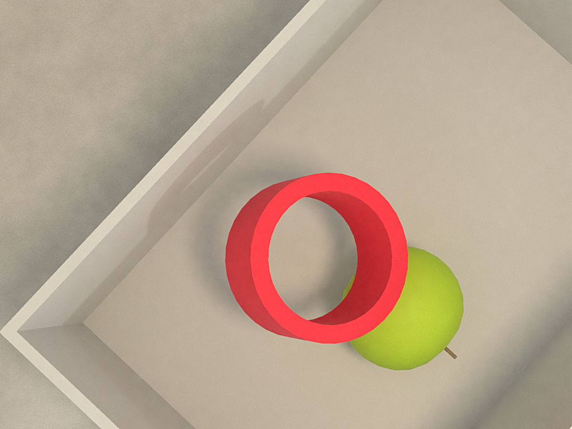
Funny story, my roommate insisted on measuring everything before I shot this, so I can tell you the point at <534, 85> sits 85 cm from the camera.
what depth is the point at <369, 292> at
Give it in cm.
about 71 cm
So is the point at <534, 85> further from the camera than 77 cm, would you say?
yes
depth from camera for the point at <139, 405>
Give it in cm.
about 73 cm
